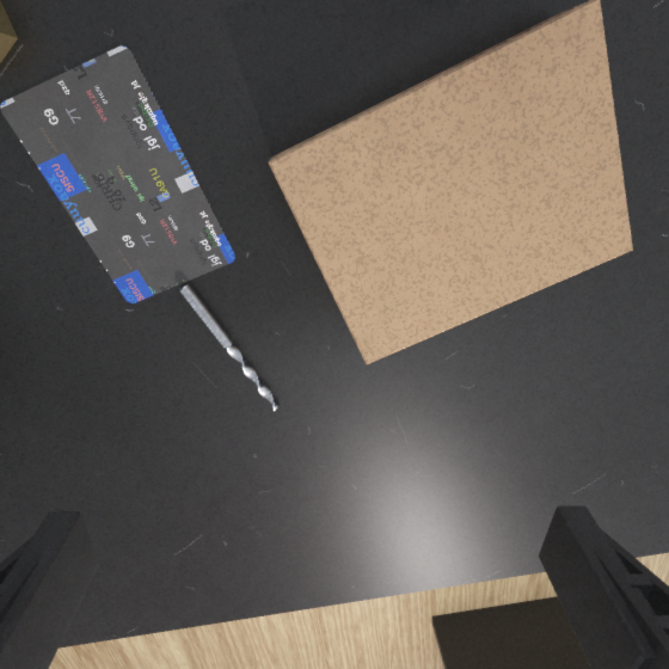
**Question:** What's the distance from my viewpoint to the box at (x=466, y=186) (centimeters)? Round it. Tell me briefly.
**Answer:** 16 cm from the camera.

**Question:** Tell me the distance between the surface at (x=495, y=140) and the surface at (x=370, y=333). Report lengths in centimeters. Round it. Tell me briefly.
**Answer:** Around 9 cm, point to point.

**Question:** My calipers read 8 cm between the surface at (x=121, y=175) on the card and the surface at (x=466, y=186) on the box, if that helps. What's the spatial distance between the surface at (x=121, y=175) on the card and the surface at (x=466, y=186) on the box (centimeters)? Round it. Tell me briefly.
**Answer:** 8 cm

